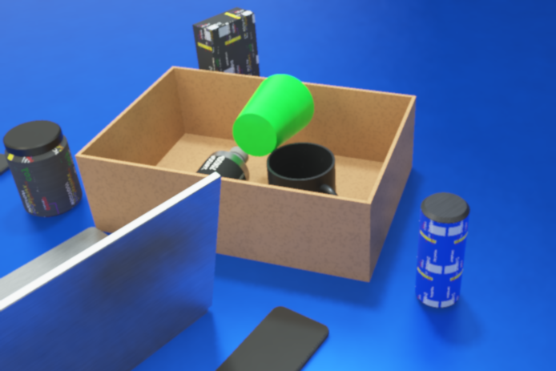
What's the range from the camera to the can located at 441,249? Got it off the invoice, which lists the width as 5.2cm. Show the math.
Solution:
Physical span ≈ 5.2 cm (your figure)
Endpoints: (418, 247), (464, 252)
Span in pixels = √((464 − 418)² + (252 − 247)²) = 46 px
Focal length ≈ 690 px
Distance = focal length × physical span / span in pixels = 690 × 5.2 / 46 = 78.0 cm
